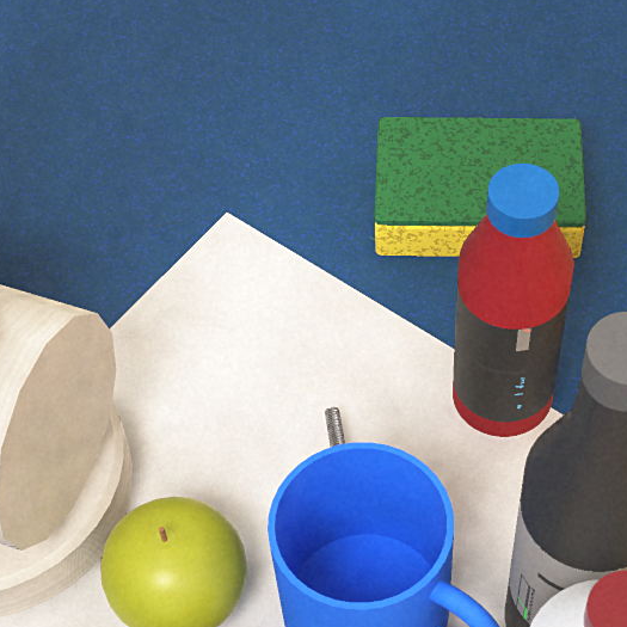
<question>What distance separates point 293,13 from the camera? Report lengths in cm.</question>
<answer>92.1</answer>
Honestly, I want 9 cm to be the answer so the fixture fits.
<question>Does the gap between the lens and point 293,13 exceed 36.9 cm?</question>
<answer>yep</answer>
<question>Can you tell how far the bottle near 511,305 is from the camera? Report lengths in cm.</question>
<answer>64.8</answer>
